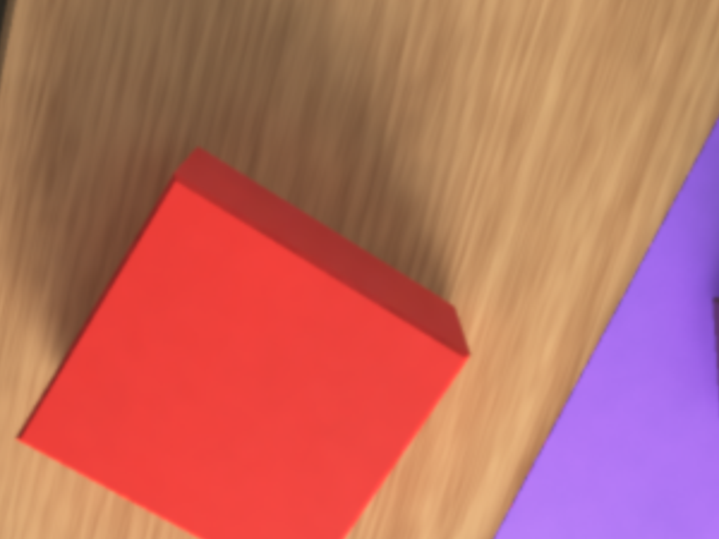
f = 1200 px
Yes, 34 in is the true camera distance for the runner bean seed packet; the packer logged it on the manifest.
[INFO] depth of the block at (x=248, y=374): 8.2 in.
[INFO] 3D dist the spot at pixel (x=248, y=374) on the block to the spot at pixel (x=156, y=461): 0.9 in.
